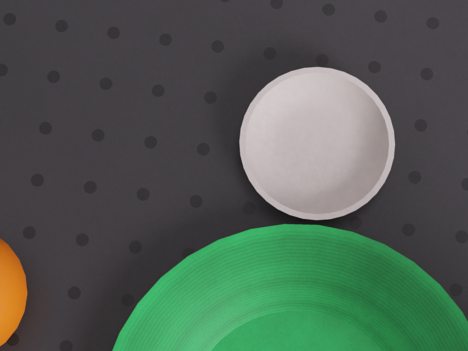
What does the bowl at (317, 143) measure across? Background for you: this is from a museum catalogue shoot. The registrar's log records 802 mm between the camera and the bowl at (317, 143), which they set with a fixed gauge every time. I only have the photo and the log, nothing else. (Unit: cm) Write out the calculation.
Distance = 80.2 cm, as given
Endpoints: (262, 88), (371, 197)
Span in pixels = √((371 − 262)² + (197 − 88)²) = 154 px
Focal length ≈ 1580 px
Physical span = distance × span in pixels ÷ focal length = 80.2 × 154 ÷ 1580 = 7.8 cm
